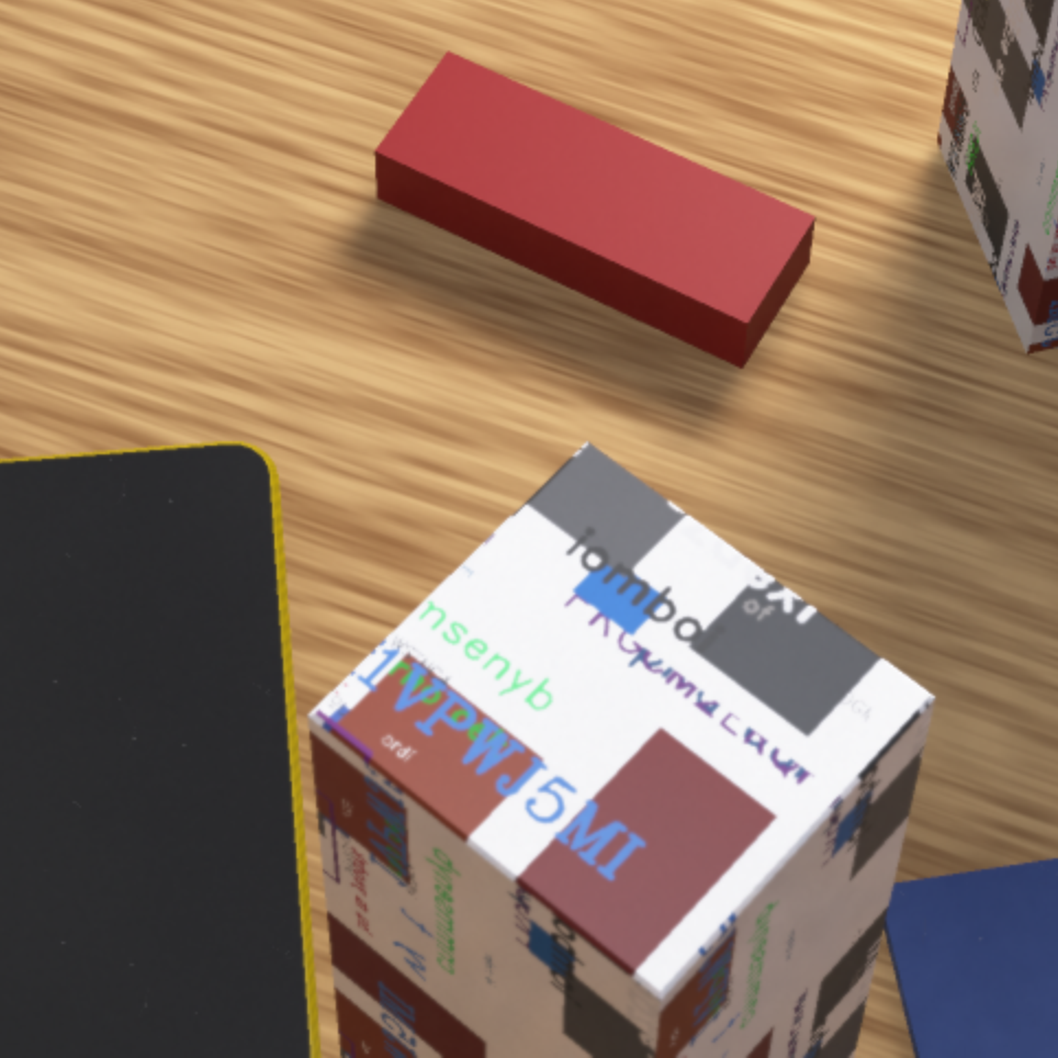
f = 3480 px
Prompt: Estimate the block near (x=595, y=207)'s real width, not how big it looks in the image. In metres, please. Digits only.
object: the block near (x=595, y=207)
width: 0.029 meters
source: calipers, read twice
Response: 0.029

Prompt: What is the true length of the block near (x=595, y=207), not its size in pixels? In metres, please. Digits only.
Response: 0.075

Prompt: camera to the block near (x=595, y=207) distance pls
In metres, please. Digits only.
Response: 0.603

